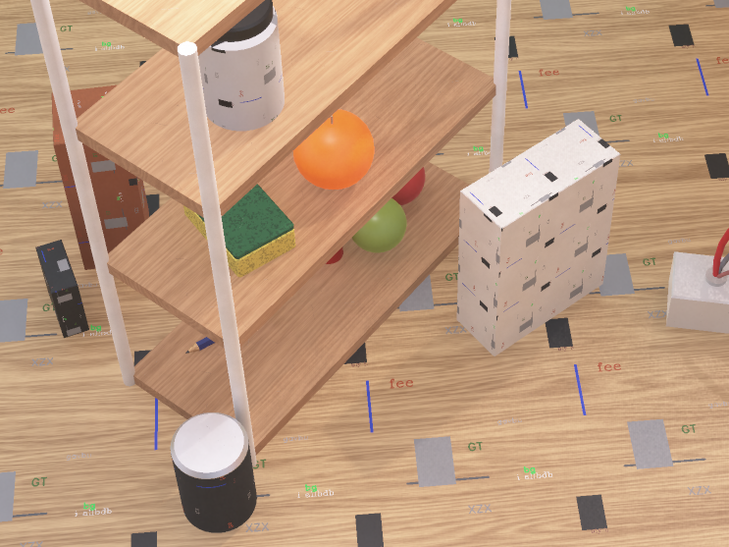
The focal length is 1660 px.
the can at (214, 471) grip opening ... 7 centimetres.
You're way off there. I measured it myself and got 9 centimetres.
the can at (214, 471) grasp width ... 9 centimetres.
